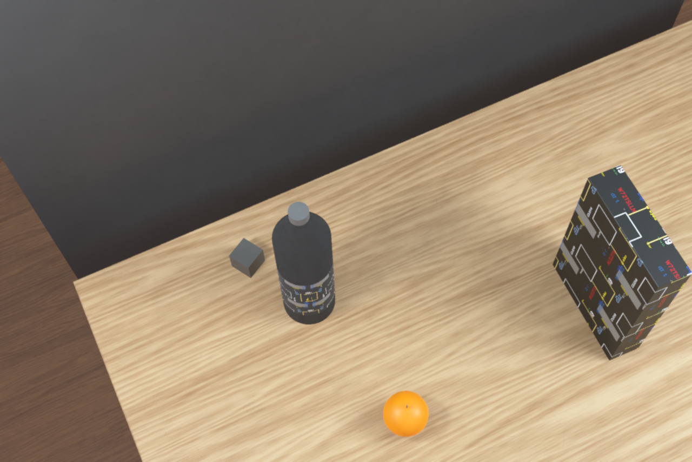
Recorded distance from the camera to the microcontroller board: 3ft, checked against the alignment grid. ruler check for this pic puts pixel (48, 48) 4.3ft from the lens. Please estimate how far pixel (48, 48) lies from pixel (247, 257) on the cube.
1.6ft
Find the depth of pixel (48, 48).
4.3ft
